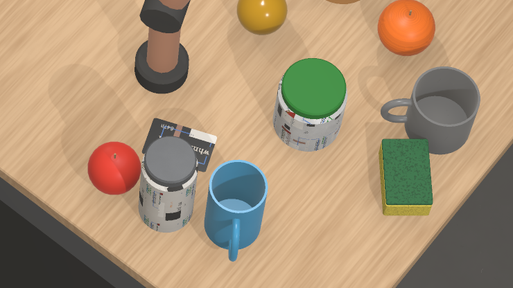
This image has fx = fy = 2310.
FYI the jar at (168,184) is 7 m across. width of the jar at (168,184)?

7 m can't be right. It looks like about 7 centimetres.

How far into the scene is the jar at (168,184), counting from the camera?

278 centimetres

